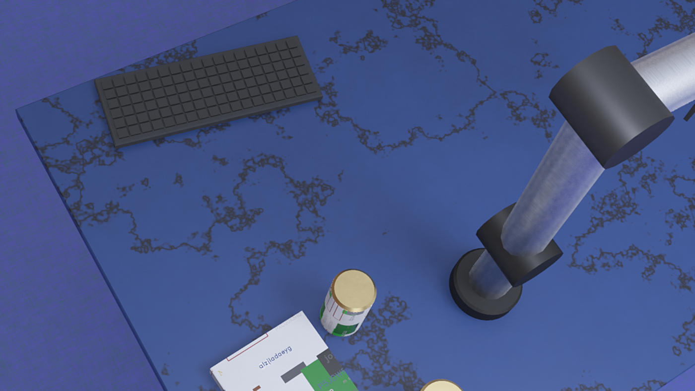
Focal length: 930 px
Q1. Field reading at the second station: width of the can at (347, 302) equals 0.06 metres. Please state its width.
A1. 0.06 metres.

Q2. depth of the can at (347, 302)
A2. 1.25 metres.

